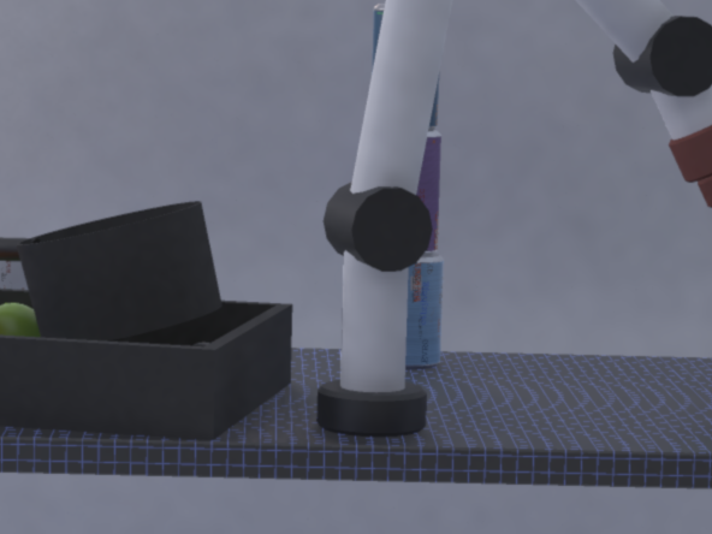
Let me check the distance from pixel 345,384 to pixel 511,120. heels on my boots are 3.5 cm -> That's roughly 68 cm.
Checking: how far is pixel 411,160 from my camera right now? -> That's 203 cm.
